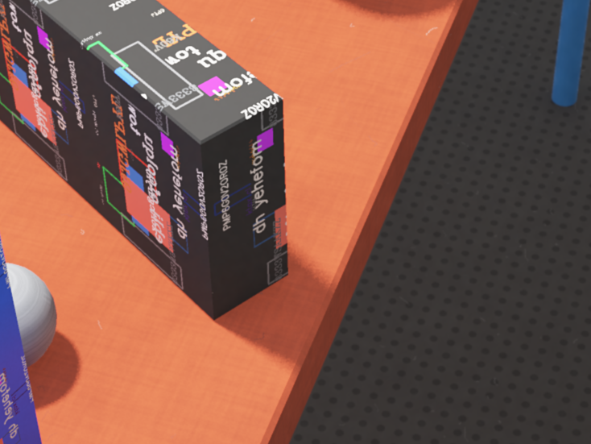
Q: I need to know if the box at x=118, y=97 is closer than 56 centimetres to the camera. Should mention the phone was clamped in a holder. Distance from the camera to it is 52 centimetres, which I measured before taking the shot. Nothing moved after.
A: Yes
